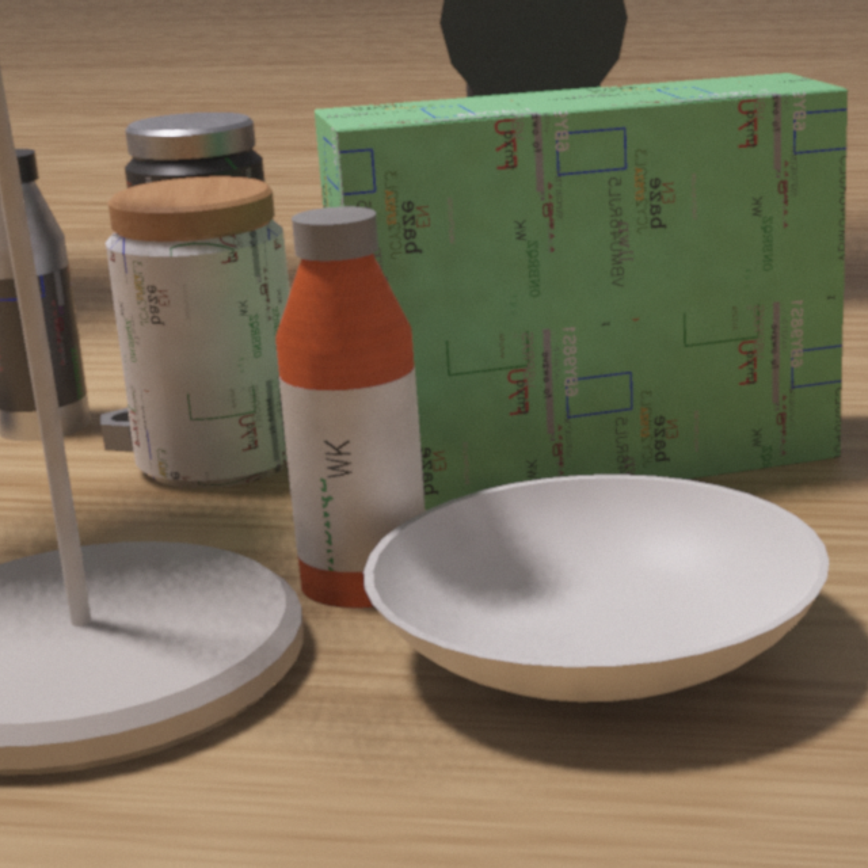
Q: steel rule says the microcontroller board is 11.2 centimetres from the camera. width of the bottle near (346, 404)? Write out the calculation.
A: Depth ≈ 59.3 cm
Edges: (284, 412), (416, 402)
Span in the image = √((416 - 284)² + (412 - 402)²) = 132 px
Focal length ≈ 1630 px
Actual span = depth × span in the image / focal length = 59.3 × 132 / 1630 = 4.8 cm
